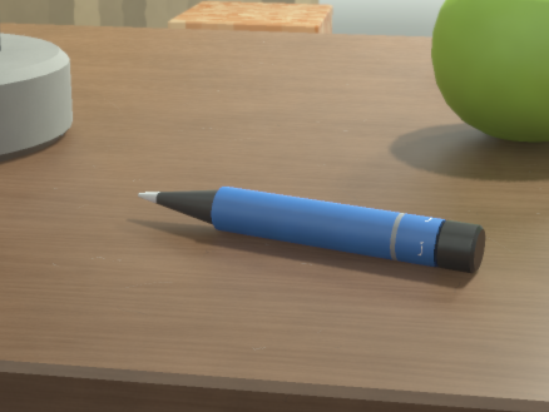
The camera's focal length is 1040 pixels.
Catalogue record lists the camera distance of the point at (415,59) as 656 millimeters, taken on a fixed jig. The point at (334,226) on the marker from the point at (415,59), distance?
about 364 millimeters

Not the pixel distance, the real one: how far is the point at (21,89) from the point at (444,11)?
about 177 millimeters

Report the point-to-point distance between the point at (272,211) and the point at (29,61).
about 157 millimeters

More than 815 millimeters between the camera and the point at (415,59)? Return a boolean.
false

